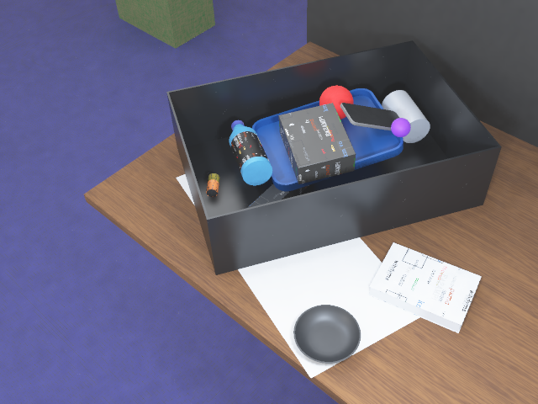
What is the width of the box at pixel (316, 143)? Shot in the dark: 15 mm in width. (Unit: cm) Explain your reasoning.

Distance ≈ 132.1 cm
Edge pixels: (286, 150), (346, 135)
Size in pixels = √((346 - 286)² + (150 - 135)²) = 62 px
Focal length ≈ 630 px
Actual size = distance × size in pixels / focal length = 132.1 × 62 / 630 = 13.0 cm
